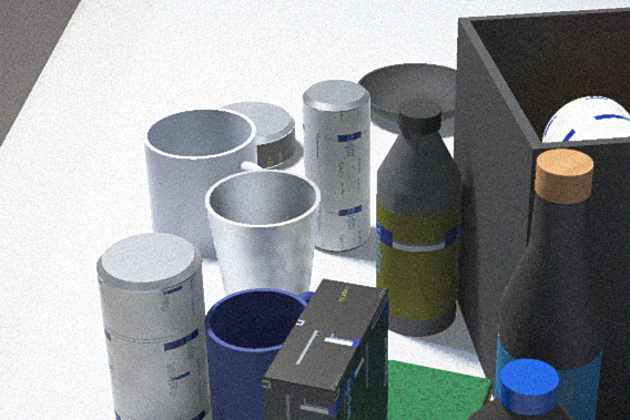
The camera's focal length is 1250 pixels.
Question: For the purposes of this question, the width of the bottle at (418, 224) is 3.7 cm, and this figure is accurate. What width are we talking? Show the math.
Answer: Actual span = 3.7 cm, as given
No estimate is needed, so the answer is 3.7 cm.
